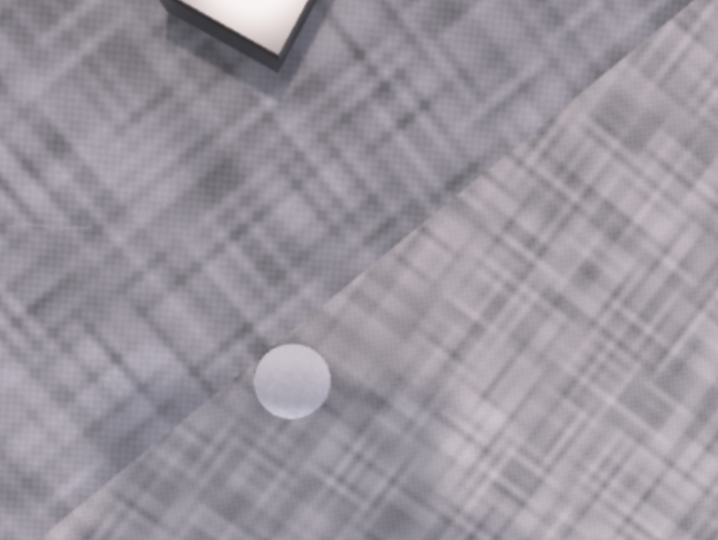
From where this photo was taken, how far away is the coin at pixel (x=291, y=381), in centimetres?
21 centimeters
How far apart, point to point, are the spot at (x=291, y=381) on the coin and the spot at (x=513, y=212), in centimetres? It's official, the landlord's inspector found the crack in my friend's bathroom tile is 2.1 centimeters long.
7 centimeters
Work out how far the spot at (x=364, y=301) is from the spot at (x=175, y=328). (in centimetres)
5 centimeters
